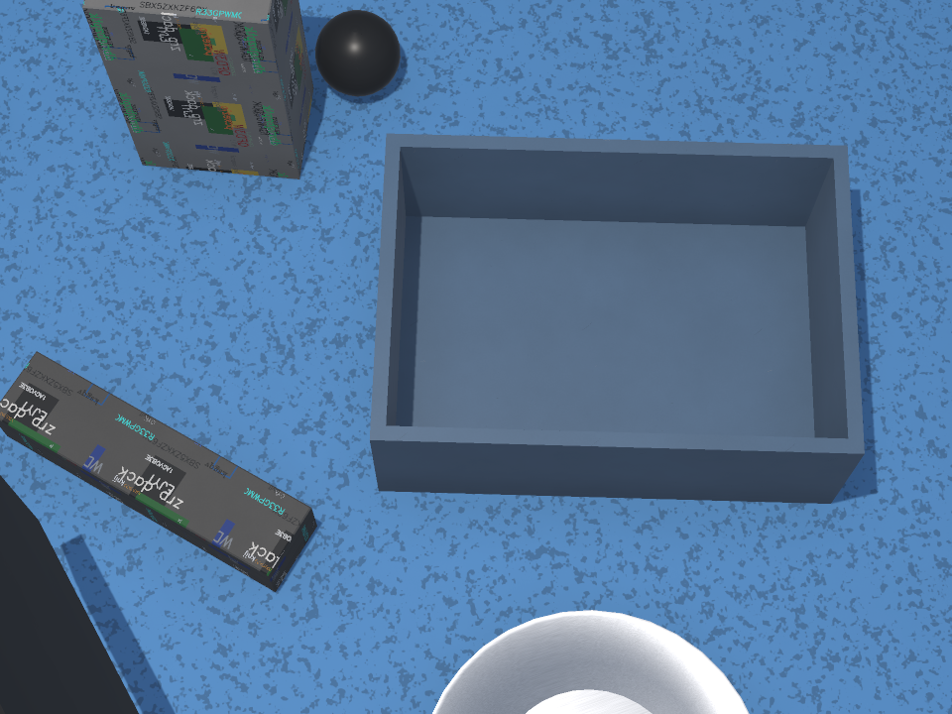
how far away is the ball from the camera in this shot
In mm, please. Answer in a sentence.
The range from the camera to the ball is 1012 mm.
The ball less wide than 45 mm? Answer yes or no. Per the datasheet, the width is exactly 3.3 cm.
yes
